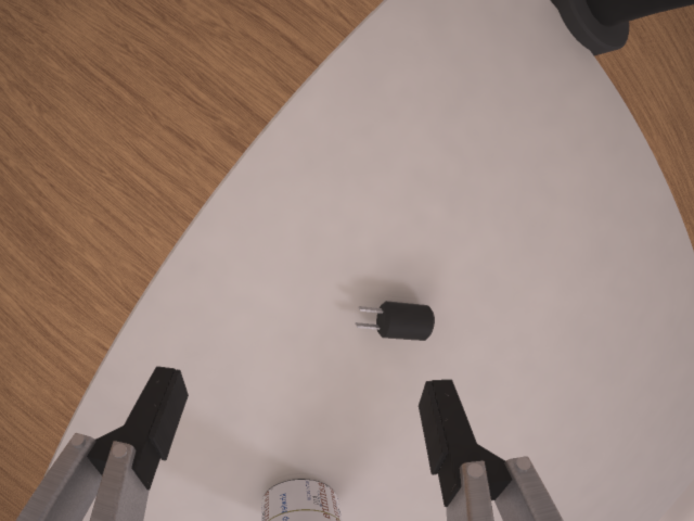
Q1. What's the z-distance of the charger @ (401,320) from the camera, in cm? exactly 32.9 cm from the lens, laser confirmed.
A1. 32.9 cm

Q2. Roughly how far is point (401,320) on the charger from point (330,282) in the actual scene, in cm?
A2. 7.4 cm

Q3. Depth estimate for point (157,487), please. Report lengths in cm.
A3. 36.6 cm

